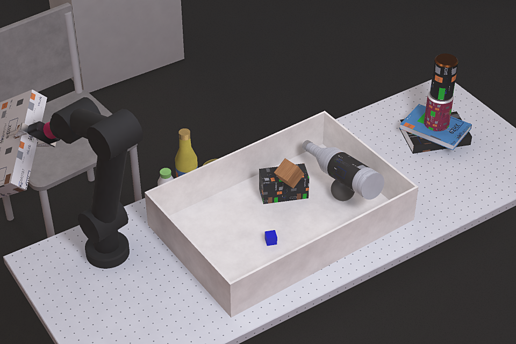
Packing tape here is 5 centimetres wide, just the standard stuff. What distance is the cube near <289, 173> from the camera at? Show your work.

Physical size ≈ 6.7 cm
Opposite edges: (279, 165), (299, 180)
Size in pixels = √((299 - 279)² + (180 - 165)²) = 25 px
Focal length ≈ 1020 px
Distance = focal length × physical size / size in pixels = 1020 × 6.7 / 25 = 273.4 cm
